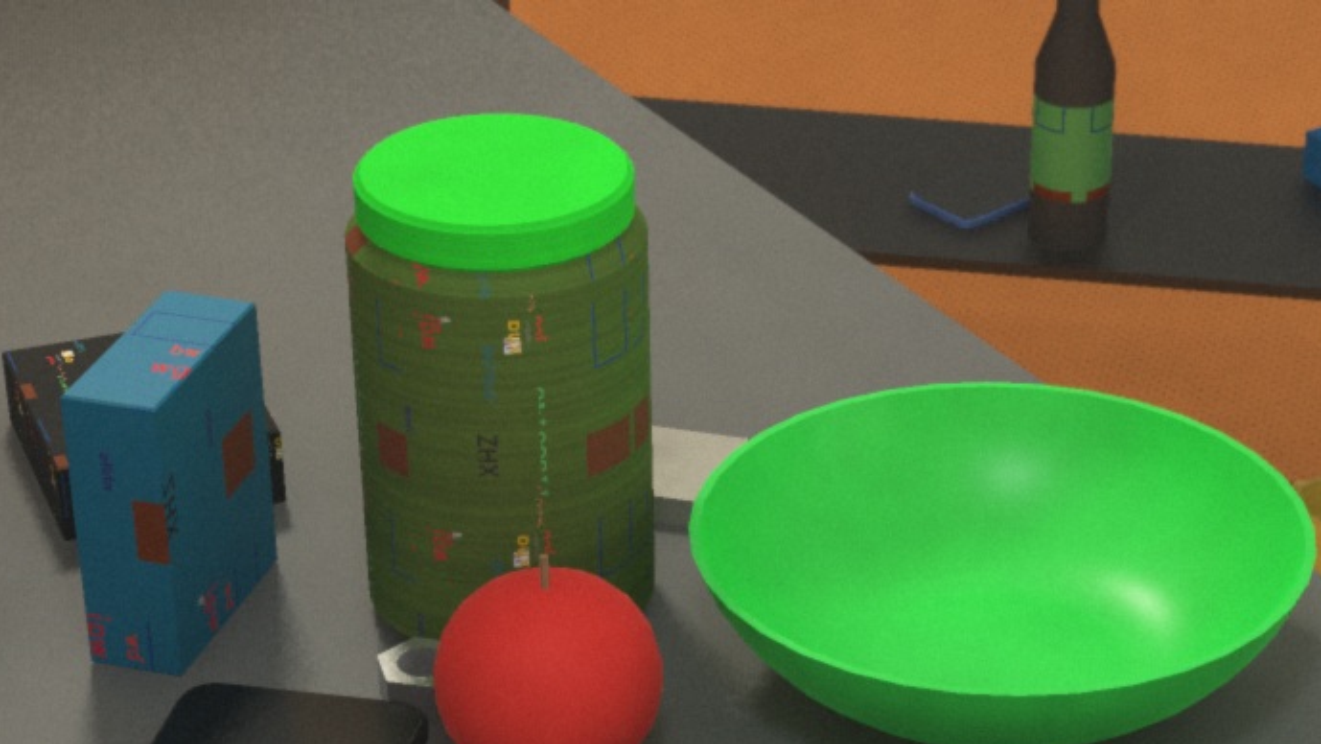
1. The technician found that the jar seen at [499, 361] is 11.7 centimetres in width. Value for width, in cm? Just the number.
11.7
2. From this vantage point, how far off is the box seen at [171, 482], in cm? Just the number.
147
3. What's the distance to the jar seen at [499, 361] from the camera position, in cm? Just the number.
144
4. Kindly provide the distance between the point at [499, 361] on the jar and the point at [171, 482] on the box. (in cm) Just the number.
14.3
